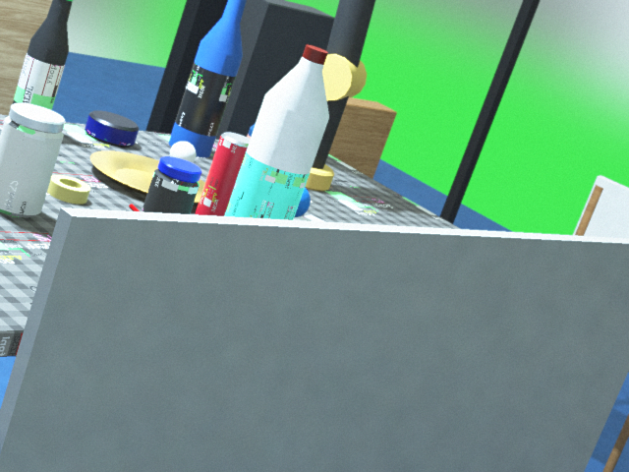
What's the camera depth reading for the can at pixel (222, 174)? ~1.82 m
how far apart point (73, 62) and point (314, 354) ~5.82 m
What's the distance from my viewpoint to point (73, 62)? ~7.08 m
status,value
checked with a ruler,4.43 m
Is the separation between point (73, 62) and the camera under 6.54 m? Yes
